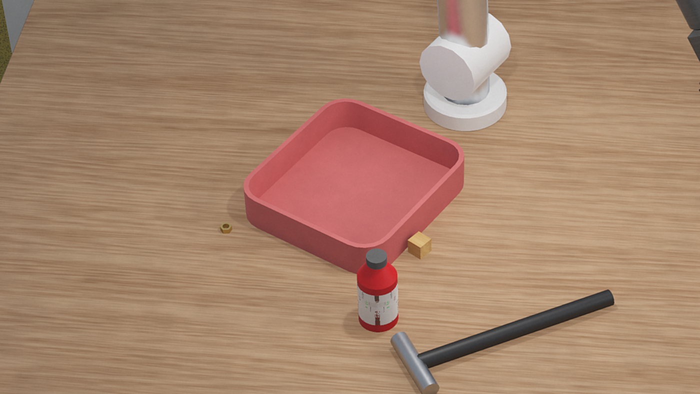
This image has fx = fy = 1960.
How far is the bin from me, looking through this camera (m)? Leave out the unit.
3.1
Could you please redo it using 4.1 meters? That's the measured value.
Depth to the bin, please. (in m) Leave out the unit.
4.1
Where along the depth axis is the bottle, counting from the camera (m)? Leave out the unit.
3.7
